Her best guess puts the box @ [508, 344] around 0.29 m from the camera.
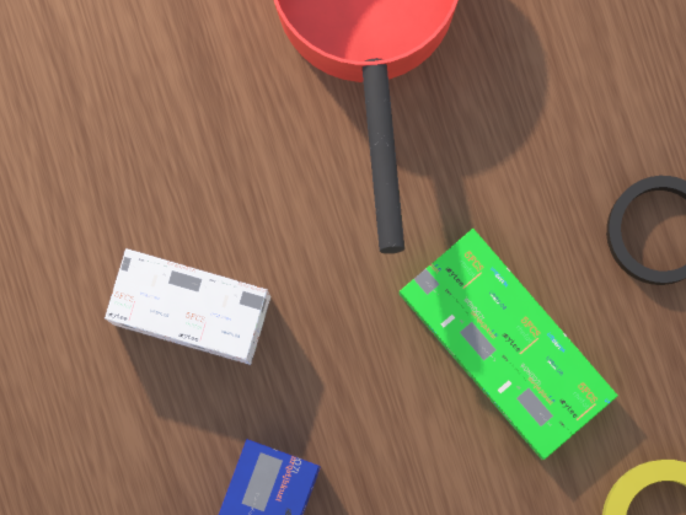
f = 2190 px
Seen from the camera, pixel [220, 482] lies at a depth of 1.96 m.
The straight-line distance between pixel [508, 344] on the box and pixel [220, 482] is 0.29 m.
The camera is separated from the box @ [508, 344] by 1.94 m.
